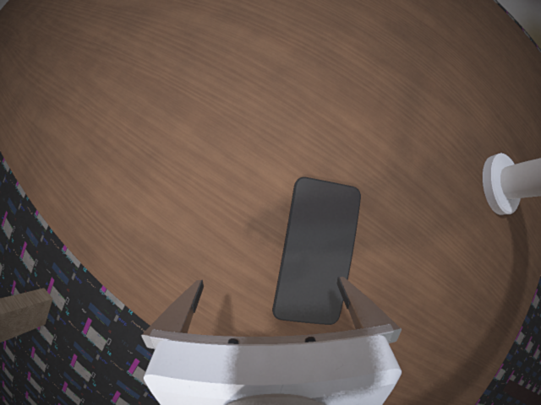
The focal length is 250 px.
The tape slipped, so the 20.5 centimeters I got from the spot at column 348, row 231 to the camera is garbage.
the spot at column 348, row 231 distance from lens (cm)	23.3
